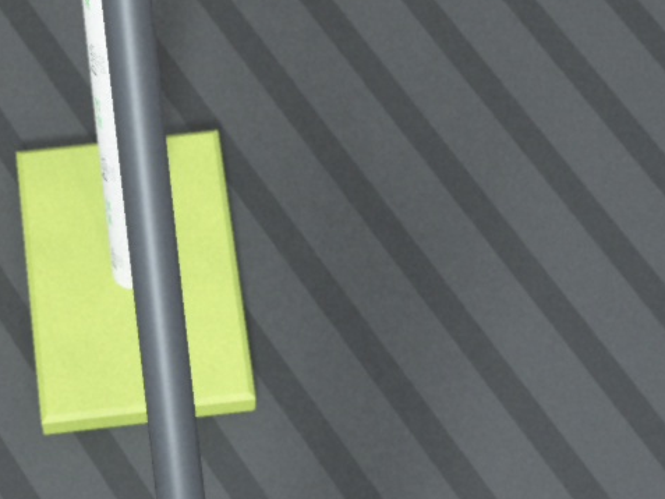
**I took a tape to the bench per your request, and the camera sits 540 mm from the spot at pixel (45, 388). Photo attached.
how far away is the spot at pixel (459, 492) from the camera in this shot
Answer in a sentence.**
It's 548 mm away.

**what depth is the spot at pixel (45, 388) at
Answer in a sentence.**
You said it's 540 mm.

